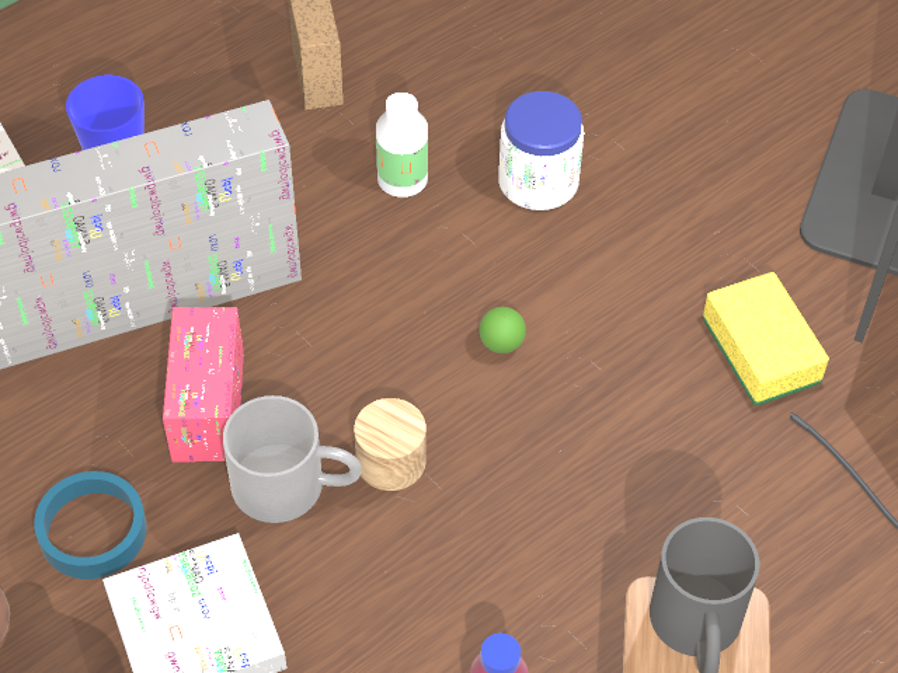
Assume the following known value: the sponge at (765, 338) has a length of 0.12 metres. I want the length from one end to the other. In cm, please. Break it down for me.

Physical size ≈ 12.0 cm (given)
No estimate is needed, so the answer is 12.0 cm.
